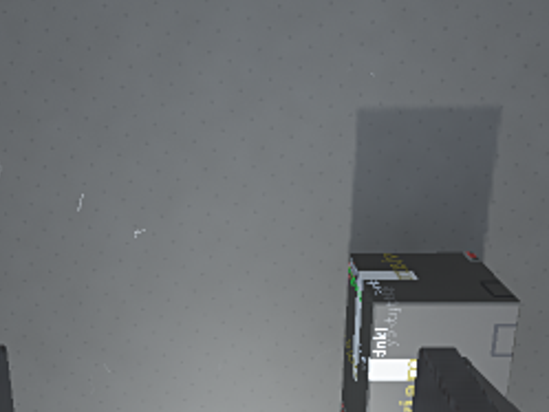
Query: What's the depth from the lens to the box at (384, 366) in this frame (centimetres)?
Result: 22.4 centimetres.
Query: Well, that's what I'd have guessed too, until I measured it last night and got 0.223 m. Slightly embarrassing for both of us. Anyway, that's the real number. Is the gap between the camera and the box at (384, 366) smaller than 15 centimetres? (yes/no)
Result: No.
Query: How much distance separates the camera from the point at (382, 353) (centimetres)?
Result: 22.1 centimetres.
